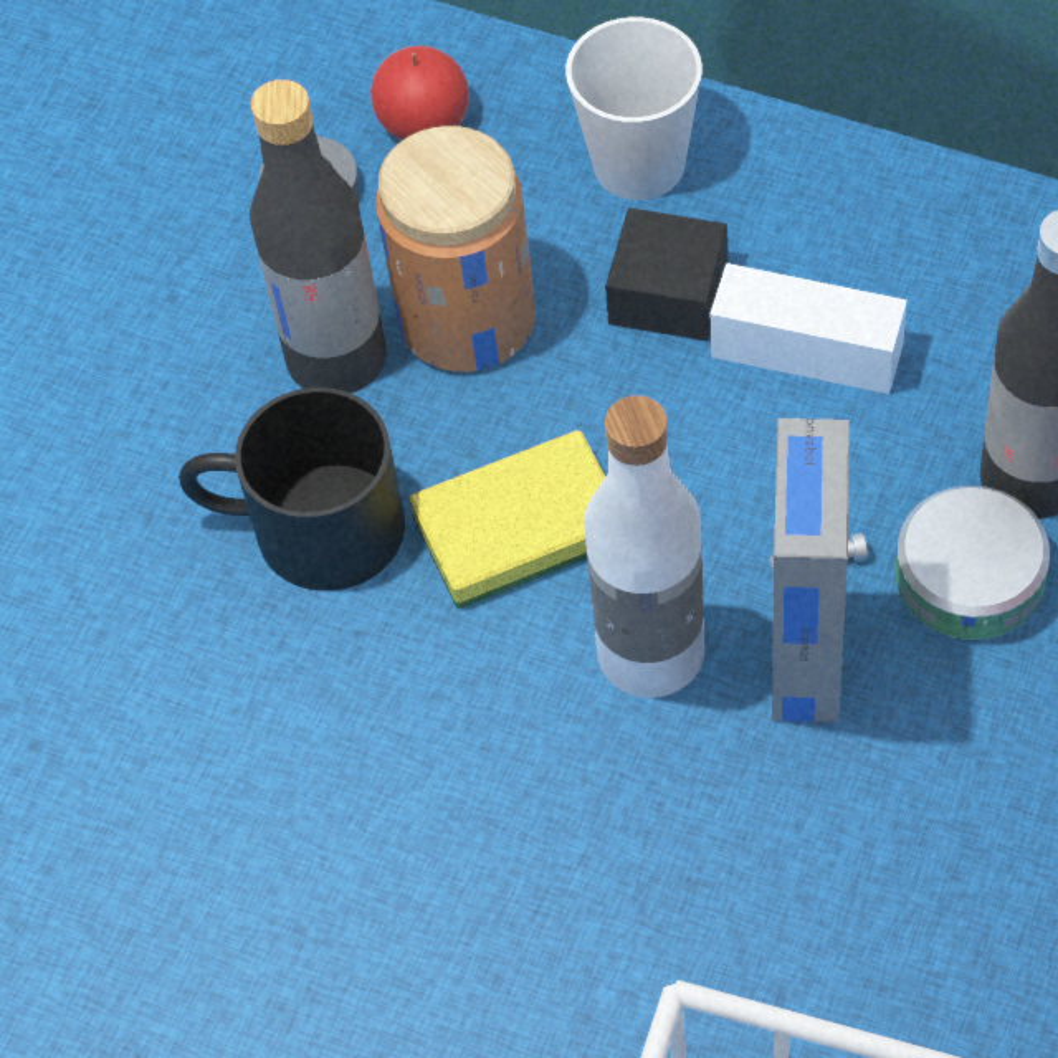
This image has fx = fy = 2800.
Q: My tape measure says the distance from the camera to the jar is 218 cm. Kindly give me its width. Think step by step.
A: Distance: about 218.0 cm (your figure)
Edge pixels: (385, 259), (526, 238)
Span in pixels = sqrt((526 - 385)^2 + (259 - 238)^2) = 143 px
Real span = distance * span in pixels / focal length = 218.0 * 143 / 2800 = 11.1 cm
